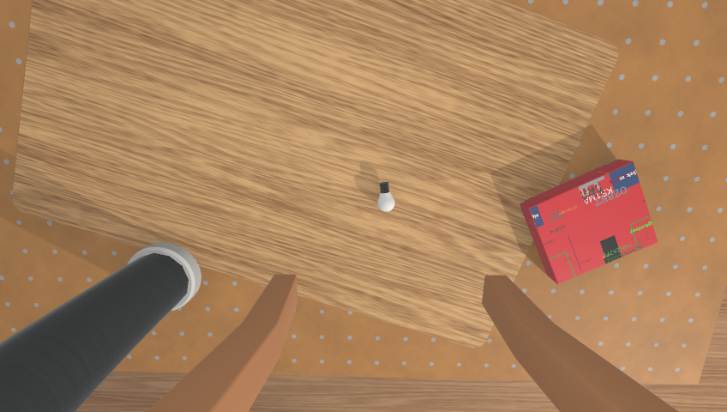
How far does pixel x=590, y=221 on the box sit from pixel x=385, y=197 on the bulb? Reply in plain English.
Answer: ~24.8 cm
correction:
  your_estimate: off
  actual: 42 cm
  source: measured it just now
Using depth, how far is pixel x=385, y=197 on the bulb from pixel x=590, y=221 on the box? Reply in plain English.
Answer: Using the given value, 42 cm.
